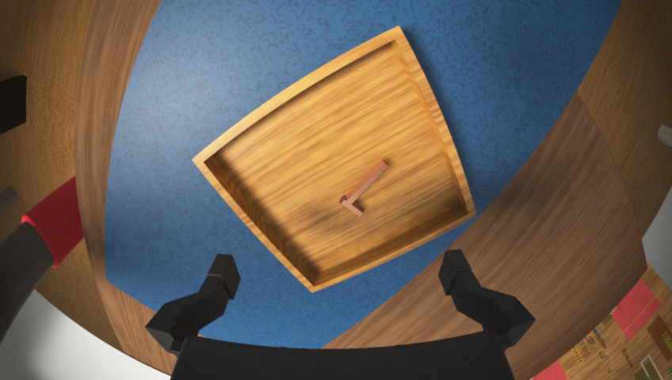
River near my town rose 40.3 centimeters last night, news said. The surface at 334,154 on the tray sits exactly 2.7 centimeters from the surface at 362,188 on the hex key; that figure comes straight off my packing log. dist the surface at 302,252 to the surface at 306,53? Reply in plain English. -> Straight line: 13.9 centimeters.
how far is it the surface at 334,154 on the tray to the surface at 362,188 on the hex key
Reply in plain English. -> You said it's 2.7 centimeters.
